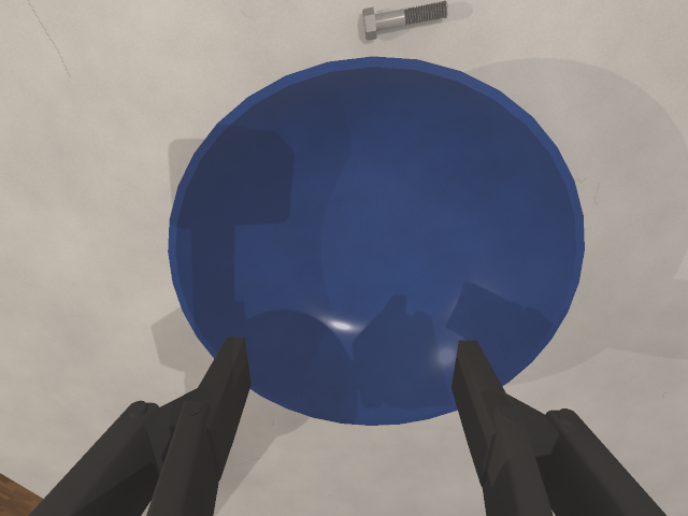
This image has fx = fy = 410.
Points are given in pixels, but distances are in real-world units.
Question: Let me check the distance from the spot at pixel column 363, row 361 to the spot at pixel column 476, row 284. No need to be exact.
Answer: about 0.07 m

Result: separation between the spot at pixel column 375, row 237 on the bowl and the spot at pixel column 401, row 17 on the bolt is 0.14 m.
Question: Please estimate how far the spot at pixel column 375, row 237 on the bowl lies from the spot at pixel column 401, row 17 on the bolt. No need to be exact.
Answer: 0.14 m

